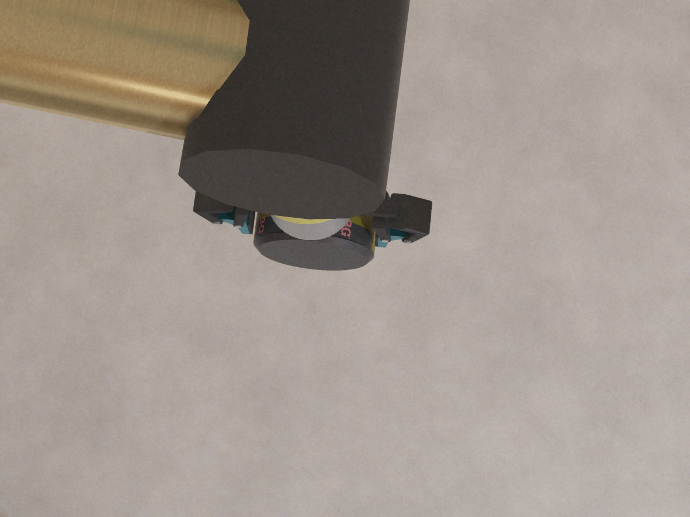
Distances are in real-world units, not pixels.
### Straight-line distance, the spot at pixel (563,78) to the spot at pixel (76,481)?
Around 601 millimetres.

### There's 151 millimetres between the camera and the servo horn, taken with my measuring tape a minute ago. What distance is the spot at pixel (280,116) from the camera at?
Around 544 millimetres.

